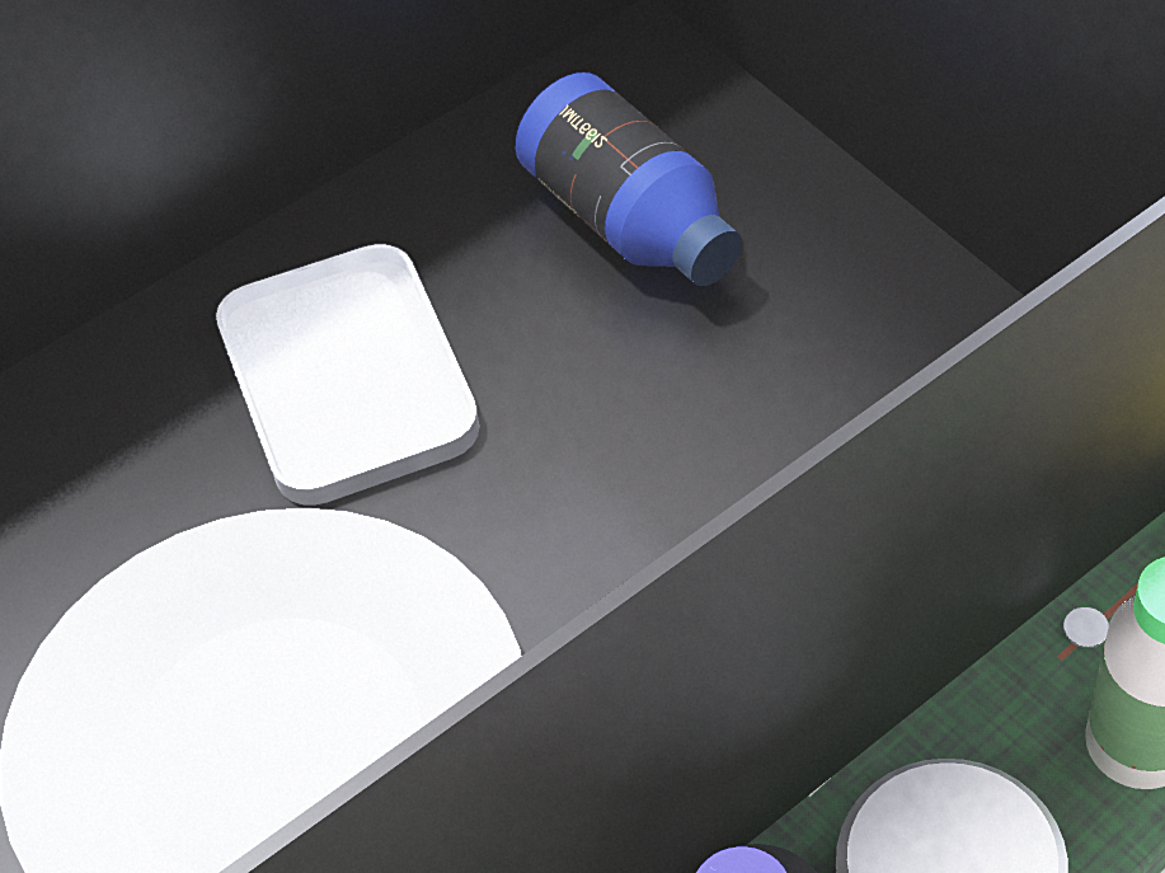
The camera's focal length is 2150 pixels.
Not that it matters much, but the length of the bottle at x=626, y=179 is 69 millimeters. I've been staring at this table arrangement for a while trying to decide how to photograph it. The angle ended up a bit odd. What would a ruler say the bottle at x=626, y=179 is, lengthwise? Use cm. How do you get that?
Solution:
True size = 6.9 cm (from the question)
Answer: 6.9 cm
